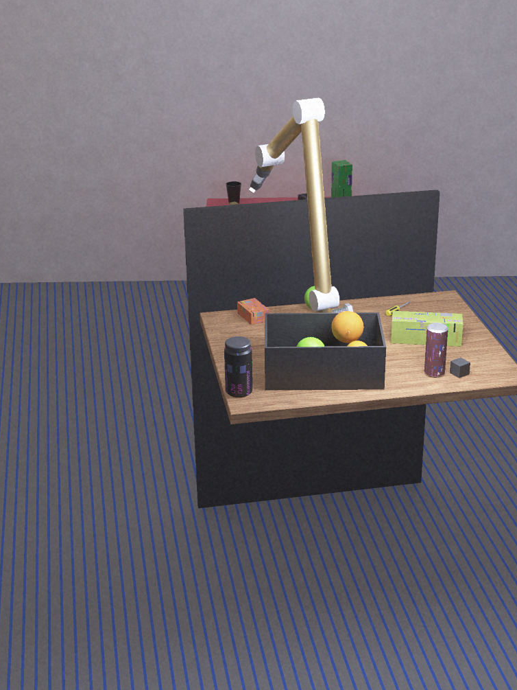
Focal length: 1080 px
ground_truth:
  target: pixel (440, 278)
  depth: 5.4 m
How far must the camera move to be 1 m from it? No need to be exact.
4.4 m

